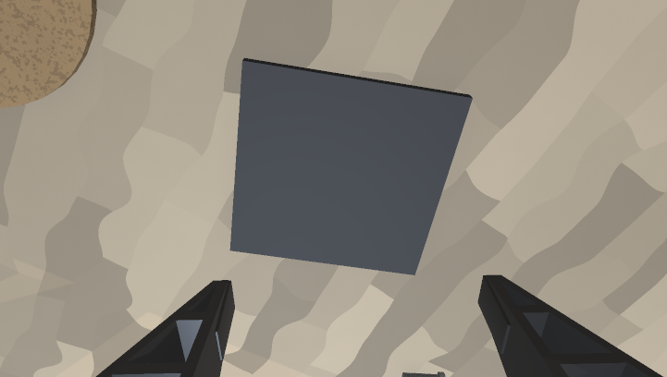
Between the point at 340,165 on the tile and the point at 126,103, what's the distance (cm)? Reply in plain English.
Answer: As the crow flies, the point at 340,165 on the tile to the point at 126,103 is 9.4 centimetres.
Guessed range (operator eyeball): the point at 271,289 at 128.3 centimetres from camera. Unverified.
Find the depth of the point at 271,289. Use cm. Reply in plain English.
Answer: The point at 271,289 is at a depth of 23.7 centimetres.
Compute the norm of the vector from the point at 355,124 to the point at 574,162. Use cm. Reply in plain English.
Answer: In the real scene, the point at 355,124 and the point at 574,162 are separated by 10 centimetres, point to point.
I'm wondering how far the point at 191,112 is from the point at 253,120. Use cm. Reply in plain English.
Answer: The segment joining the point at 253,120 and the point at 191,112 has a length of 2.7 centimetres.
